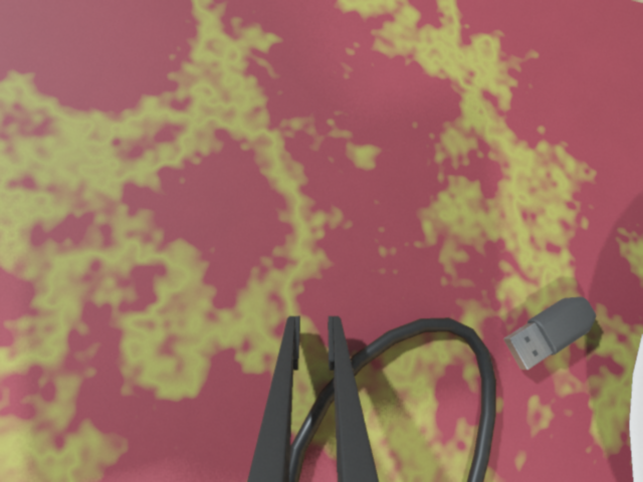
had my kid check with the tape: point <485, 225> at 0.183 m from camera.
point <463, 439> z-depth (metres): 0.161
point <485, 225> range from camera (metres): 0.183
